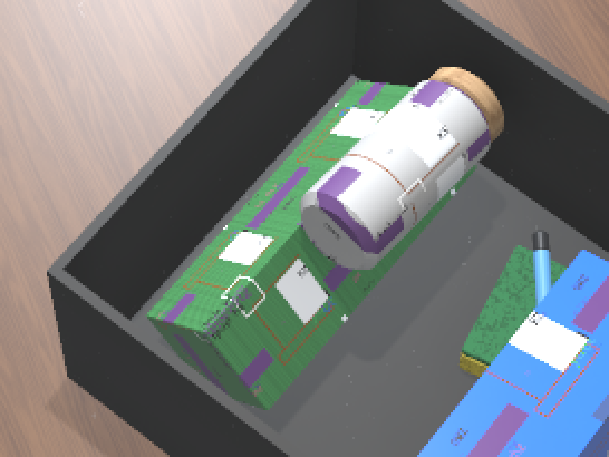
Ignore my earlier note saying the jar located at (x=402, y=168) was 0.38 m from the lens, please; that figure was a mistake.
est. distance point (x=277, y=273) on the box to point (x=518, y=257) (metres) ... 0.17
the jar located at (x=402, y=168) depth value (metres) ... 1.45
